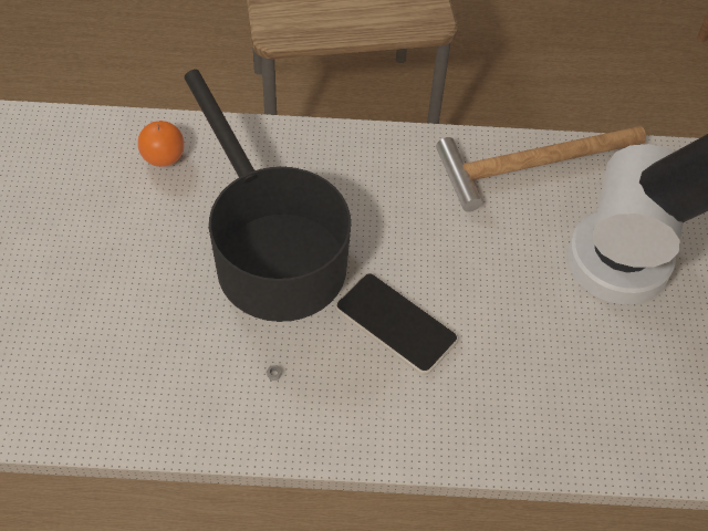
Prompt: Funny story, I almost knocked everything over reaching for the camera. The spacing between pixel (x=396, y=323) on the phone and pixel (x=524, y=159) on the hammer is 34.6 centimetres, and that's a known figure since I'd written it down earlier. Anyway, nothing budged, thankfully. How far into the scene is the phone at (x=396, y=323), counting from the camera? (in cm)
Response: 143.7

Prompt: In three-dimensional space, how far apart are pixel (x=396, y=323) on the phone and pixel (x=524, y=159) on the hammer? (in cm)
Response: 34.6

